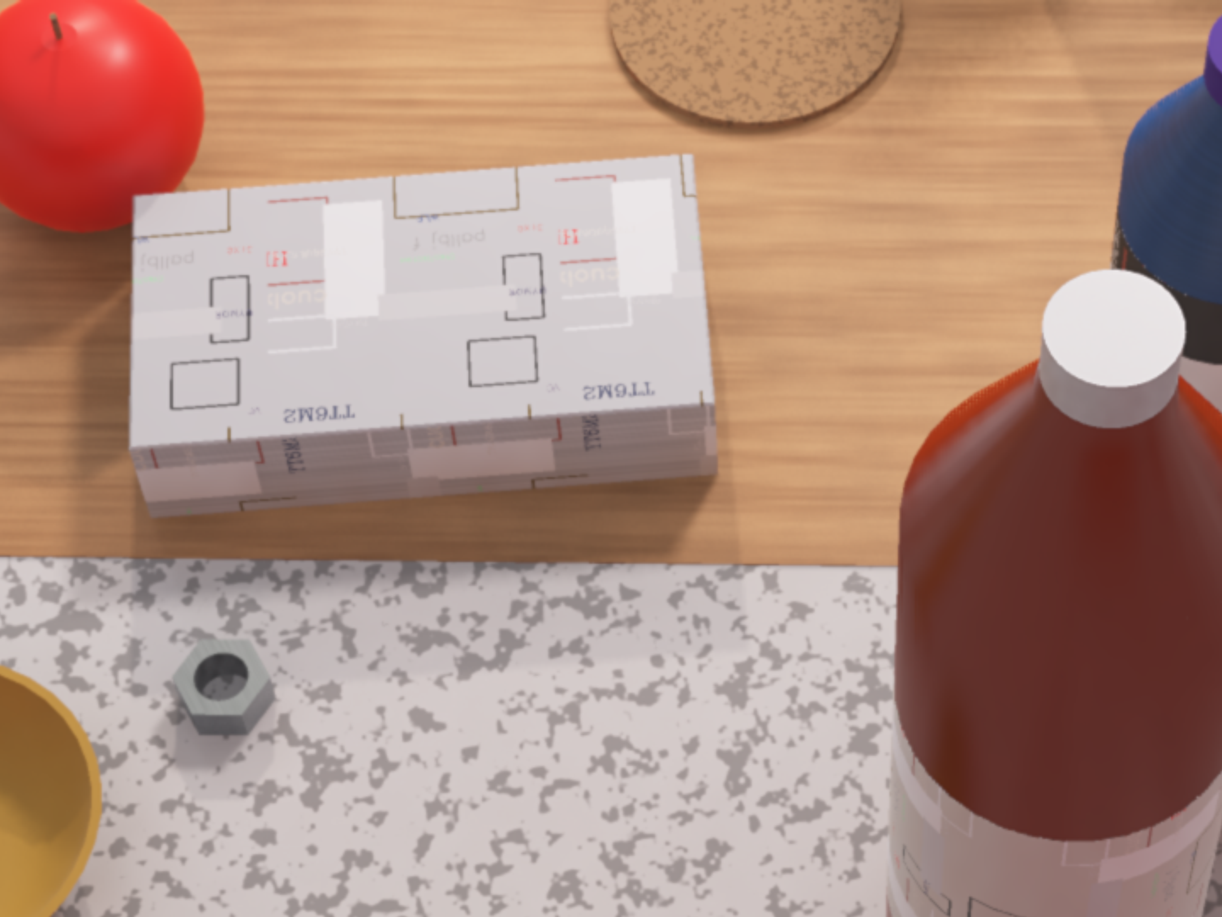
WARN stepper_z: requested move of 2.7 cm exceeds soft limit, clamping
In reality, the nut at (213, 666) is 2.6 cm wide.
